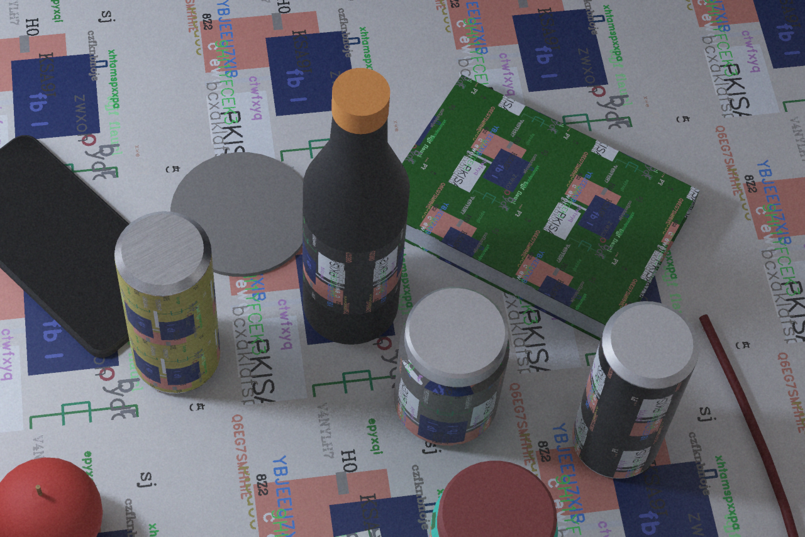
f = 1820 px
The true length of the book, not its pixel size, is 0.175 m.
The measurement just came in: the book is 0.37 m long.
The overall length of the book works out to 0.37 m.
